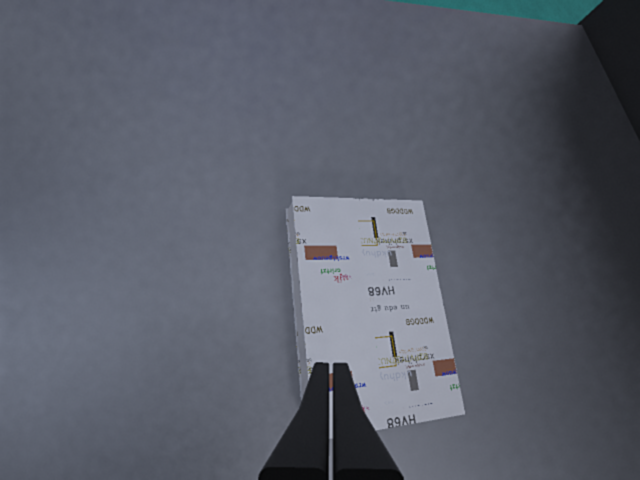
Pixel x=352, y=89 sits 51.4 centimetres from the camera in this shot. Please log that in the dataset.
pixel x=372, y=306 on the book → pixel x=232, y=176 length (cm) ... 20.9
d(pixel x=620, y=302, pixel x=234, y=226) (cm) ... 55.1
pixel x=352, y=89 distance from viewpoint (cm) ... 51.4
